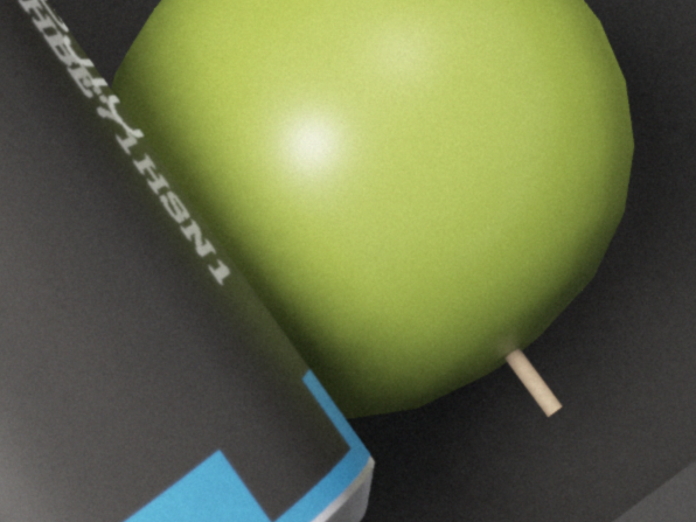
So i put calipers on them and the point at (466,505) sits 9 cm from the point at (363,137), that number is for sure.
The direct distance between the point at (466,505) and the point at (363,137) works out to 9 cm.
